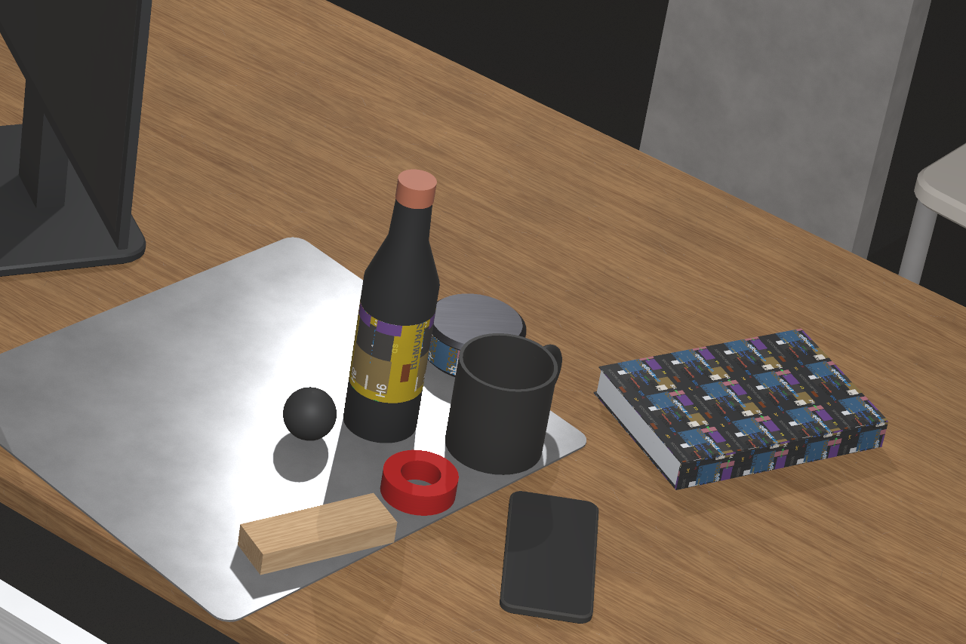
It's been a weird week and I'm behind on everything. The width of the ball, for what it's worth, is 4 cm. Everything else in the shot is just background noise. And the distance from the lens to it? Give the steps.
True size ≈ 4.0 cm, as given
Edges: (283, 414), (336, 414)
Apparent size = 336 - 283 = 53 px
Focal length ≈ 3270 px
Depth = focal length * true size / apparent size = 3270 * 4.0 / 53 = 246.8 cm
